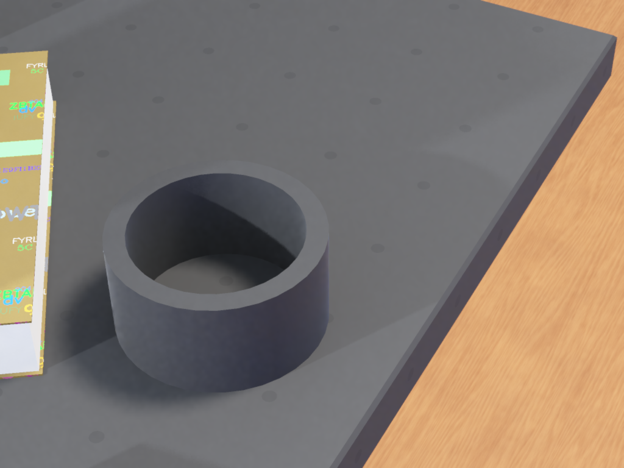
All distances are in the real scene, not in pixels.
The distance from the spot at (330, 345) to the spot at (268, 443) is 0.059 meters.
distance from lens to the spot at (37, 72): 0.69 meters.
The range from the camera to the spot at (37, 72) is 0.69 meters.
